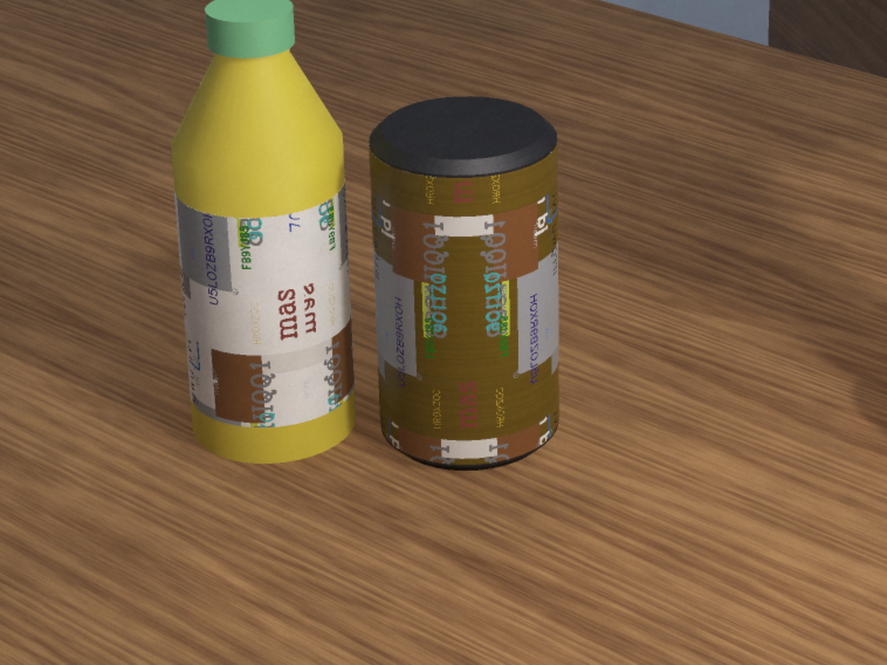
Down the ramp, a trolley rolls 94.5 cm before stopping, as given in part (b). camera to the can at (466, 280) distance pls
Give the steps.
Physical span ≈ 6.4 cm
Edges: (374, 283), (557, 282)
Span in pixels = √((557 - 374)² + (283 - 282)²) = 183 px
Focal length ≈ 2240 px
Depth = focal length × physical span / span in pixels = 2240 × 6.4 / 183 = 78.3 cm
